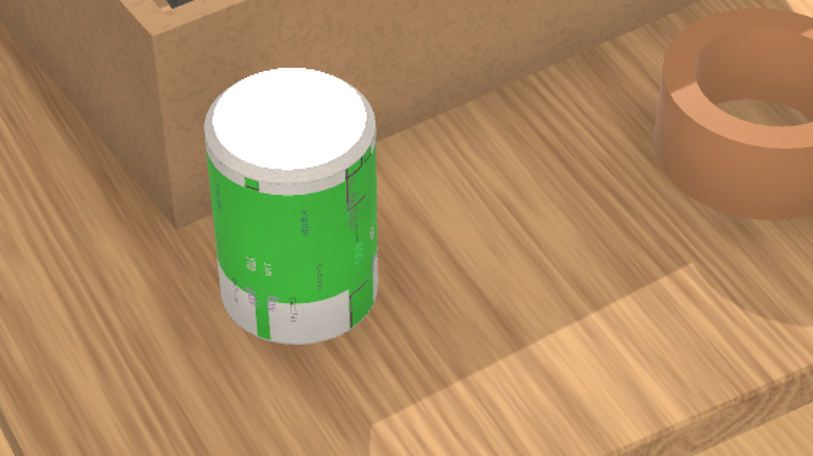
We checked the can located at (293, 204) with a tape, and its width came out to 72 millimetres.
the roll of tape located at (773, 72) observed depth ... 1005 millimetres.
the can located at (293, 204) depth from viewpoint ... 821 millimetres.
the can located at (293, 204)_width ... 72 millimetres.
